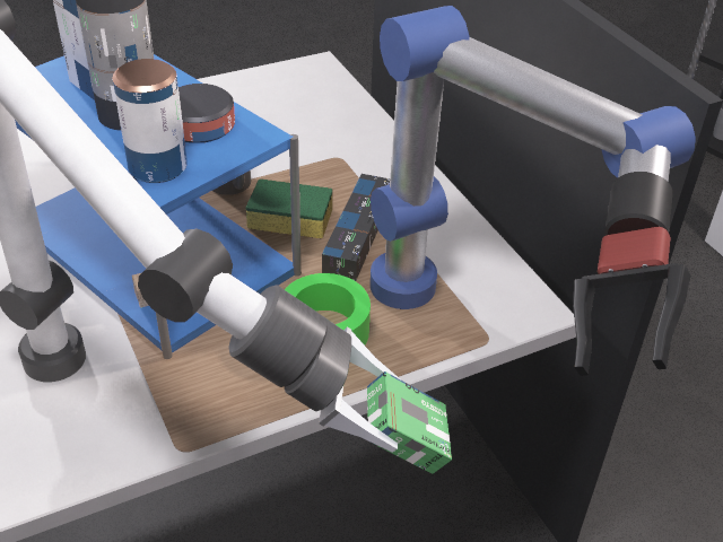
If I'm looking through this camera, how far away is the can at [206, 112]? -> About 107.3 cm
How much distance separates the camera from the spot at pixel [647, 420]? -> About 184.9 cm
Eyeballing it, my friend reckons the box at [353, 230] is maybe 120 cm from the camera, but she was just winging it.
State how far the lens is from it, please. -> About 126.1 cm
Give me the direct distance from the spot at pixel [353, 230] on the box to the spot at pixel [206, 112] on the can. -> About 28.4 cm
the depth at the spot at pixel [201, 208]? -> About 132.6 cm
